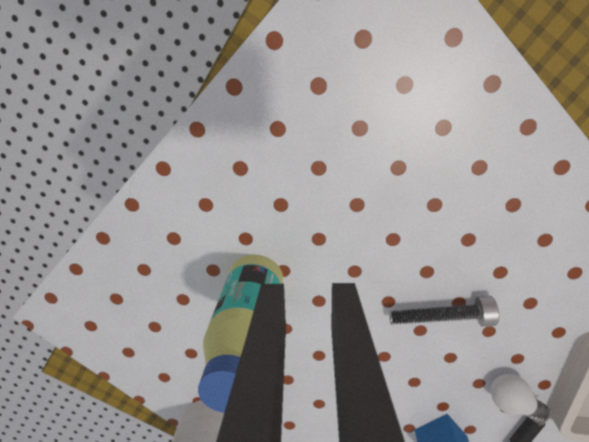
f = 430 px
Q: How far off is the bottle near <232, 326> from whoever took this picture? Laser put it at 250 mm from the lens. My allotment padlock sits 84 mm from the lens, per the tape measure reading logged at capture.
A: 250 mm
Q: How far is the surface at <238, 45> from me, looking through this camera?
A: around 268 mm
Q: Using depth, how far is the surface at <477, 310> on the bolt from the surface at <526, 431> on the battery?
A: around 138 mm
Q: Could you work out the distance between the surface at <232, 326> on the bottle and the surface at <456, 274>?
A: around 175 mm
